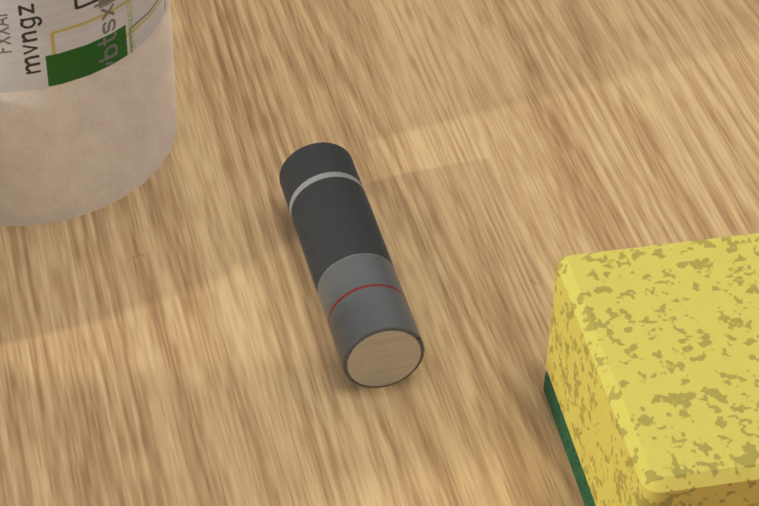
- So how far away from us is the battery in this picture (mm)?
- approx. 444 mm
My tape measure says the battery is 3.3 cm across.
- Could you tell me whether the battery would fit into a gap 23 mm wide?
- no
